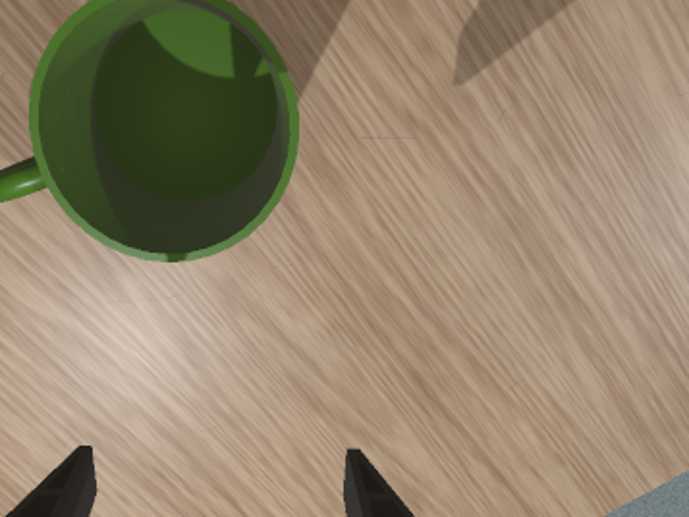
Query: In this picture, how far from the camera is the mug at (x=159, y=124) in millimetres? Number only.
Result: 283
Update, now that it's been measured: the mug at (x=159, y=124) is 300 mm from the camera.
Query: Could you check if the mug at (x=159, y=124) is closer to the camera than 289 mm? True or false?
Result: false
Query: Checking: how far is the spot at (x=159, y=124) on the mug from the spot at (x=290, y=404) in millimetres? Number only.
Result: 168
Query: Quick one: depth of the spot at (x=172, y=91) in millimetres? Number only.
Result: 297
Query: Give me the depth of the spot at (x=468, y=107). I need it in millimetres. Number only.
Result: 325
